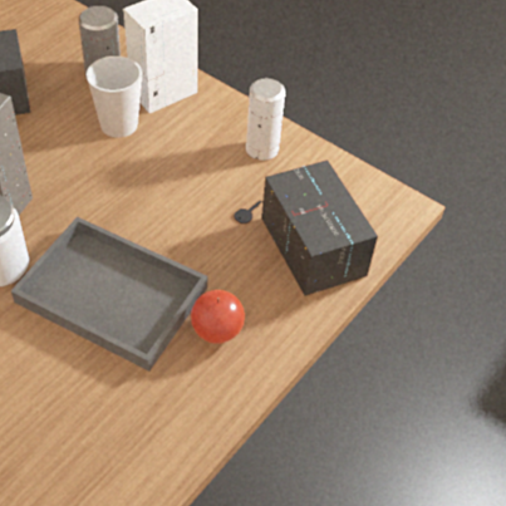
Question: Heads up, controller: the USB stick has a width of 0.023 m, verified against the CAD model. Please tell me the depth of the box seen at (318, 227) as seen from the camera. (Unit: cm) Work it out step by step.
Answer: Real span ≈ 13.2 cm
Edge pixels: (277, 248), (355, 204)
Span in pixels = √((355 − 277)² + (248 − 204)²) = 90 px
Focal length ≈ 830 px
Depth = focal length × real span ÷ span in pixels = 830 × 13.2 ÷ 90 = 121.7 cm
